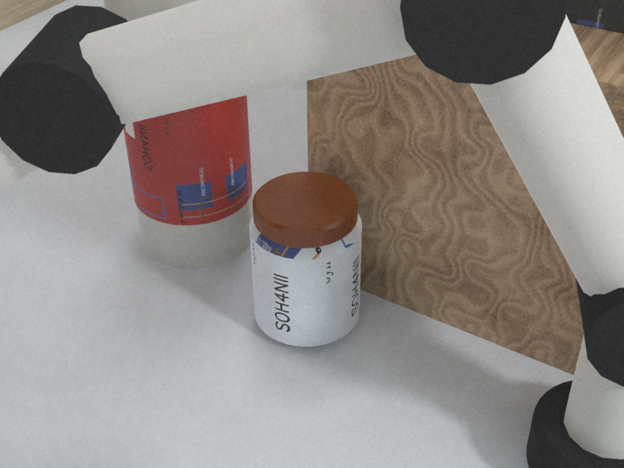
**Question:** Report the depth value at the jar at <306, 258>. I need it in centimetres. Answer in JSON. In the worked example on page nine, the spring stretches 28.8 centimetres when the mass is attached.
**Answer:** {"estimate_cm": 54.4}

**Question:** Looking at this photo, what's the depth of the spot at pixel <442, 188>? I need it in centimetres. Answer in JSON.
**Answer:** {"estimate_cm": 55.4}

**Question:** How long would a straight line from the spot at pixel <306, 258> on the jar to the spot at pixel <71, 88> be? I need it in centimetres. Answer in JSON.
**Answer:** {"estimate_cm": 19}

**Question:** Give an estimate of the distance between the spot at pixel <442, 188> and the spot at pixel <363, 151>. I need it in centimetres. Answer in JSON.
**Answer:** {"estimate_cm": 5.8}

